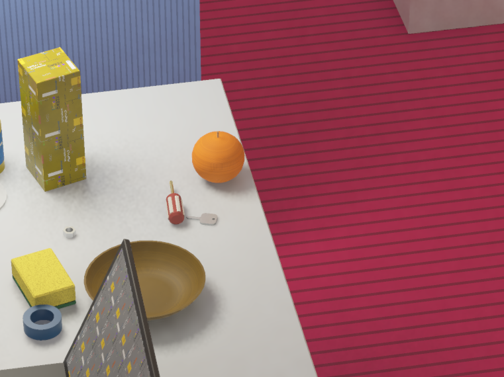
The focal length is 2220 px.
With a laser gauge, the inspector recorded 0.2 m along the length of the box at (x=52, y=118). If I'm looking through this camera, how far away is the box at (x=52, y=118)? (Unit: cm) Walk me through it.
Physical size ≈ 20.0 cm, as given
Endpoints: (47, 50), (58, 187)
Size in the image = sqrt((58 - 47)^2 + (187 - 50)^2) = 137 px
Depth = focal length * physical size / size in the image = 2220 * 20.0 / 137 = 324.1 cm
